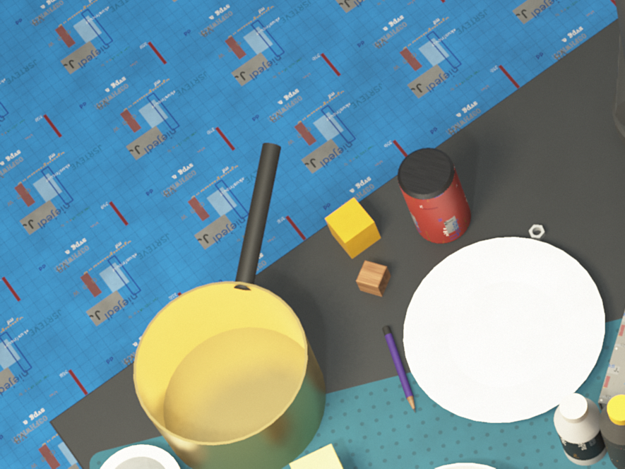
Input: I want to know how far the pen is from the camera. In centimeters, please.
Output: Around 354 cm
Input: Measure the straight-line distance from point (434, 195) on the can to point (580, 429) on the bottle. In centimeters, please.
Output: Around 33 cm
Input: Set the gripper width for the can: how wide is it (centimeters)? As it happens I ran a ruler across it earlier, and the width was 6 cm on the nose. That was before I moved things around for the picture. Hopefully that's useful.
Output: 6 cm
